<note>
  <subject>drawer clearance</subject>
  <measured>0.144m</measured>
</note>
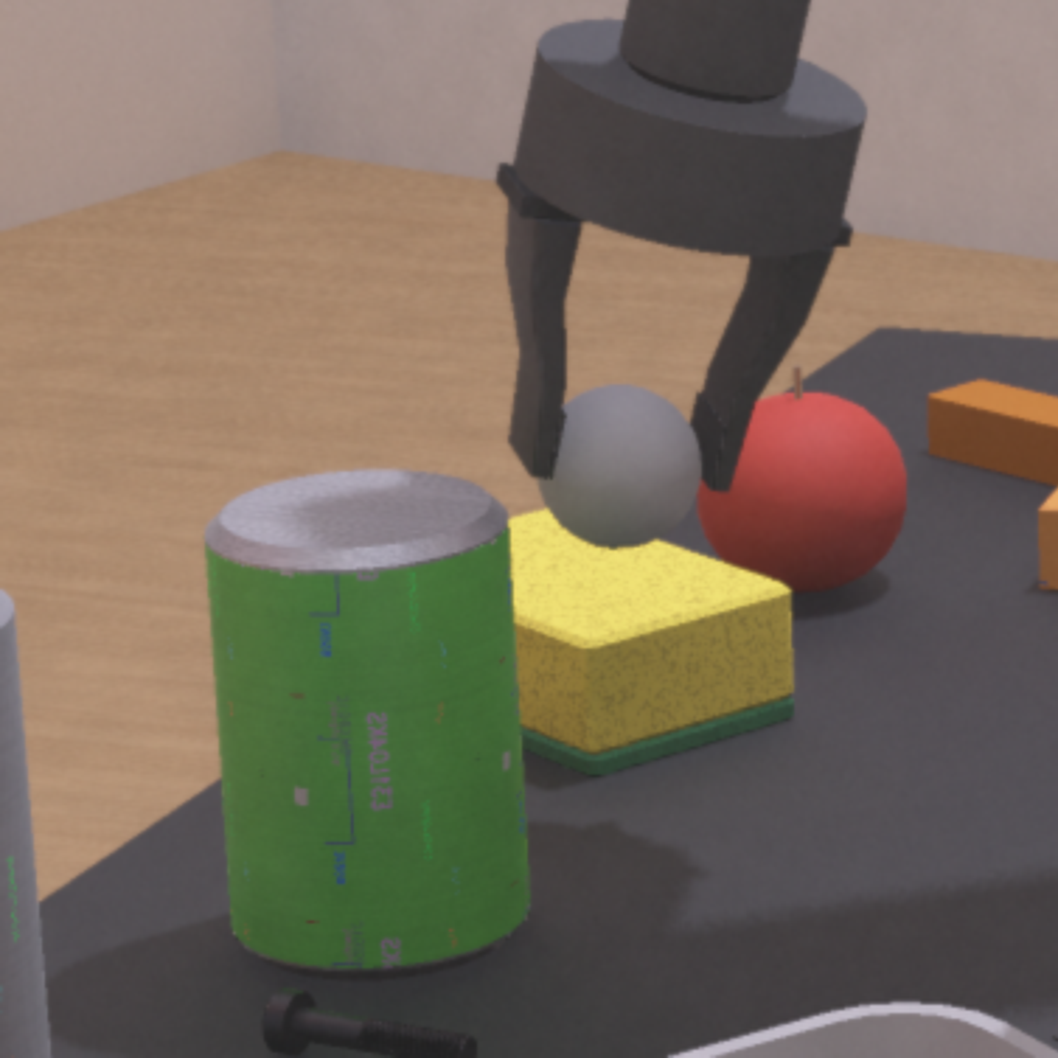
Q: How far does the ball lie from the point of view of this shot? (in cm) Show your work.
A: Physical size ~ 3.7 cm
Edge pixels: (559, 448), (695, 490)
Size in the image = sqrt((695 - 559)**2 + (490 - 448)**2) = 142 px
Focal length ~ 5030 px
Depth = focal length * physical size / size in the image = 5030 * 3.7 / 142 = 131.1 cm
